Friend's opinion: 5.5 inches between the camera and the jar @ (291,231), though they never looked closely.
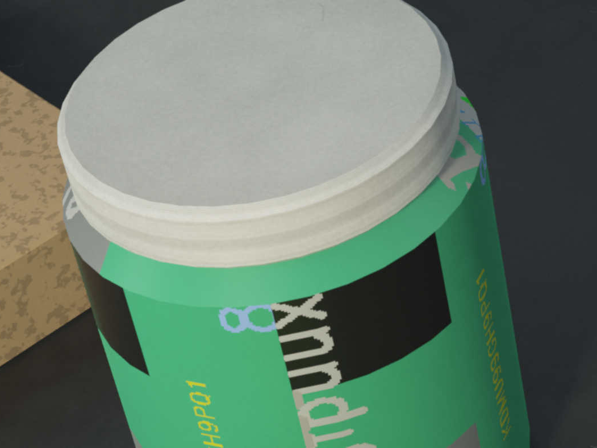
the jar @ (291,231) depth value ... 16 inches
